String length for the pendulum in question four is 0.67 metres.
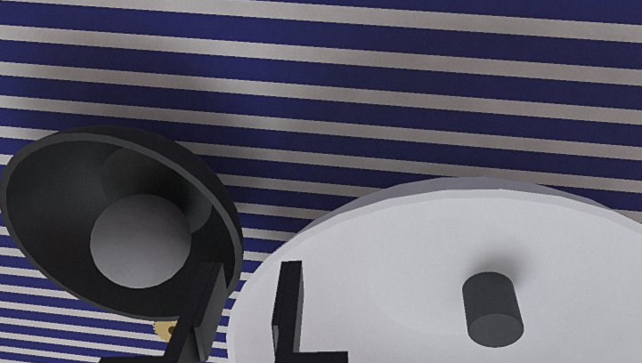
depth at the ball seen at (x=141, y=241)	0.19 metres.
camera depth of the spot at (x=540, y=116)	0.18 metres.
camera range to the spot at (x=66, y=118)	0.21 metres.
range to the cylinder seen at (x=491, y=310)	0.2 metres.
